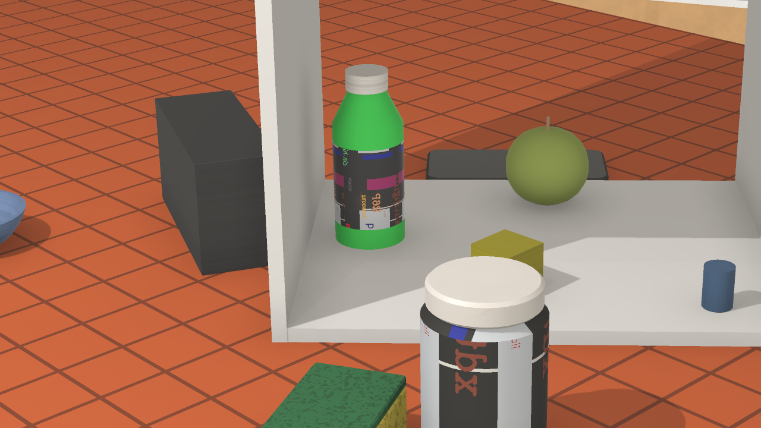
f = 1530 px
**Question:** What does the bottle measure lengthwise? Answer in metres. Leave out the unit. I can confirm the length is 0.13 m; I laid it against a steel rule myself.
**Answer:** 0.13

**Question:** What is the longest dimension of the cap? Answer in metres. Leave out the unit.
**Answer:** 0.033

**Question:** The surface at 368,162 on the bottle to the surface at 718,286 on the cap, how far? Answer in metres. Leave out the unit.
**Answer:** 0.252

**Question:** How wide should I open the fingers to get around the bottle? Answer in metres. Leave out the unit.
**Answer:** 0.049

